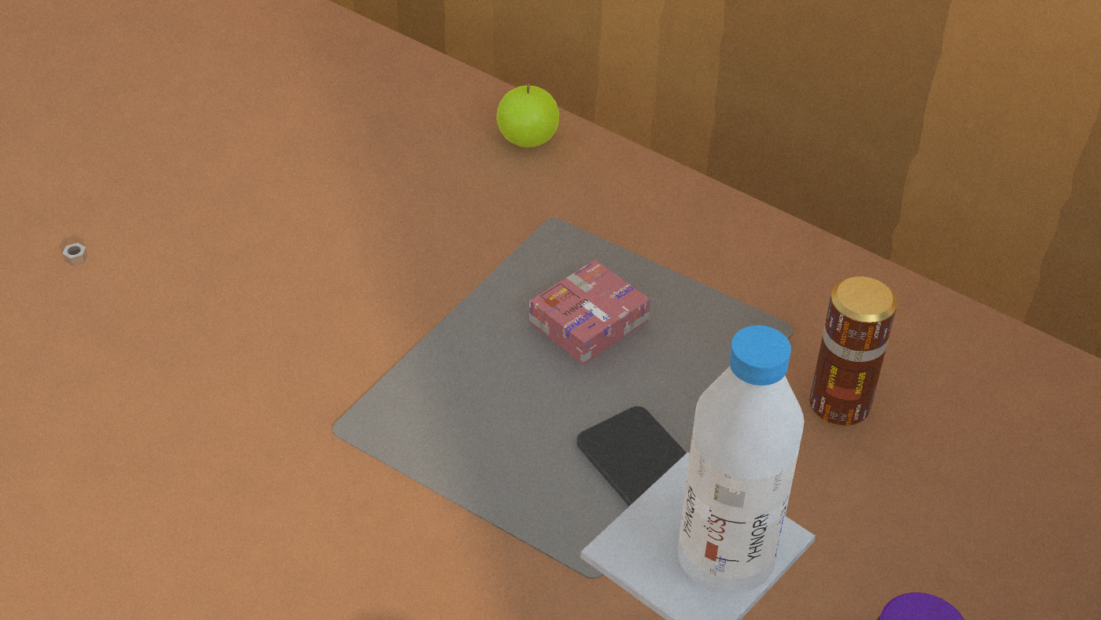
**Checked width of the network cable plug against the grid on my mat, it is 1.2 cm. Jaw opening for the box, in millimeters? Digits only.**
89

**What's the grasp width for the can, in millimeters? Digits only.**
52

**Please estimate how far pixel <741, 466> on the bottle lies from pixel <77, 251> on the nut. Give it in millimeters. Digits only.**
854

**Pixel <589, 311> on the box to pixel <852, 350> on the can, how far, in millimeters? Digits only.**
246

